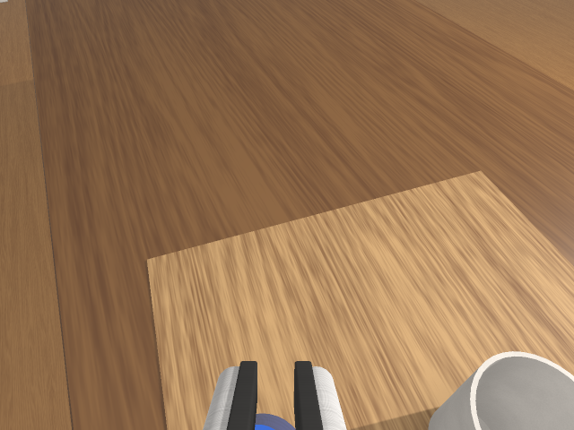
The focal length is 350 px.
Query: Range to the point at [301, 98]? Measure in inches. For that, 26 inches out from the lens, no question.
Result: 26 inches
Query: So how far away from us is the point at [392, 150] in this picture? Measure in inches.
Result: about 23 inches
